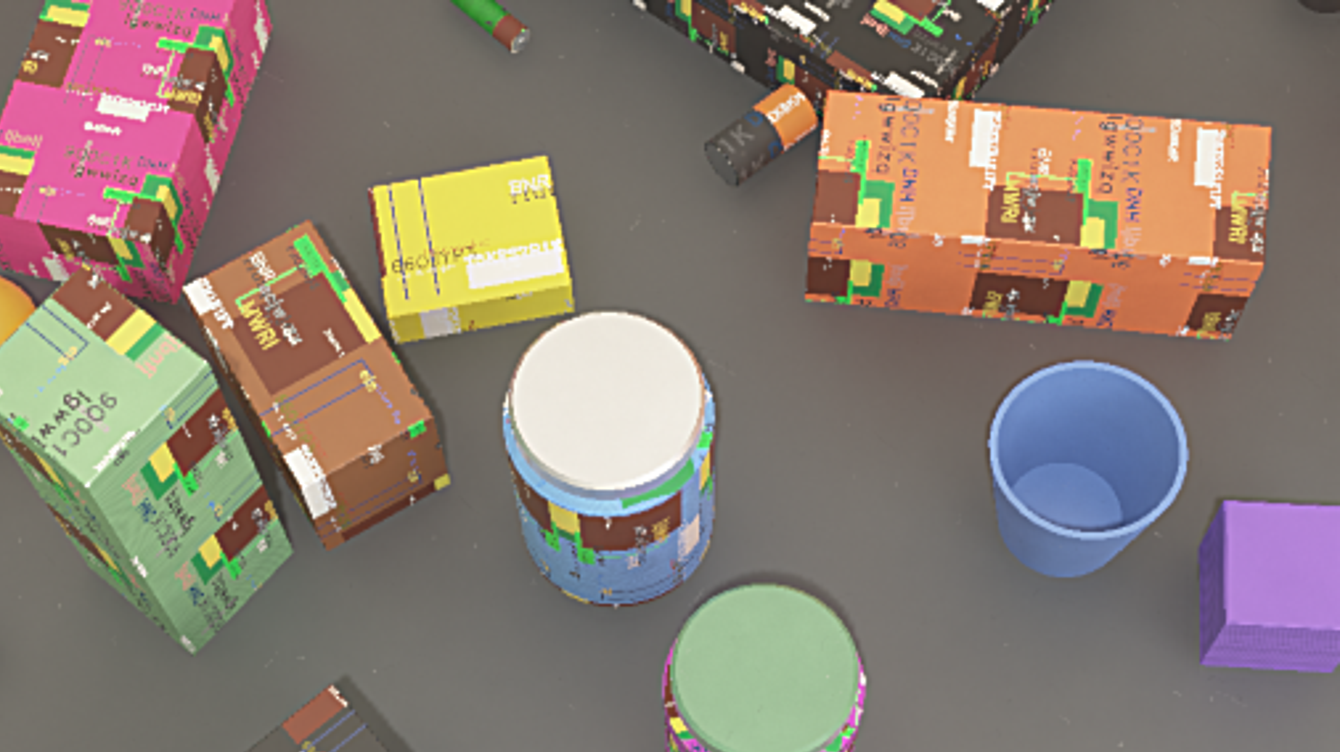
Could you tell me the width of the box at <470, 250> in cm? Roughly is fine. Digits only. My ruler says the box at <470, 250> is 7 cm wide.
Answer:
7
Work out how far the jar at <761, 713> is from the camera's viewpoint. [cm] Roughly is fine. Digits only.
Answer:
72
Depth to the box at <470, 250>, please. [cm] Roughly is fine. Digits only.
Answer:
87
